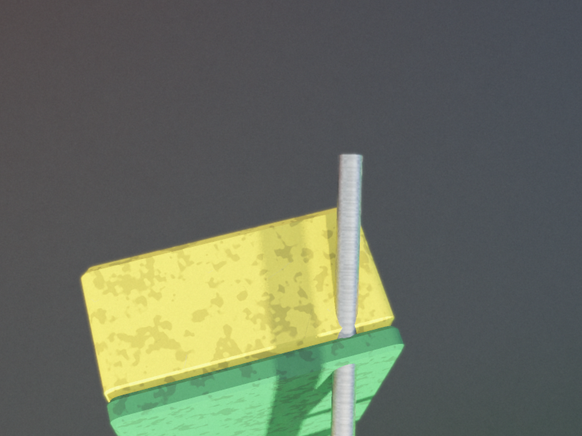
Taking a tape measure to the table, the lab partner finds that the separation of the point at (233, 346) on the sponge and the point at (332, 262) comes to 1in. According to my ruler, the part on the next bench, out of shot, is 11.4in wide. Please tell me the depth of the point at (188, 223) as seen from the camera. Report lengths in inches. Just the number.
45.8
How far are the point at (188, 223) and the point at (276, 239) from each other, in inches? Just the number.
39.5
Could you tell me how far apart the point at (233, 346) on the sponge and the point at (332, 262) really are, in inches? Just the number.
1
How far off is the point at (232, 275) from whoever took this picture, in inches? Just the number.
6.5
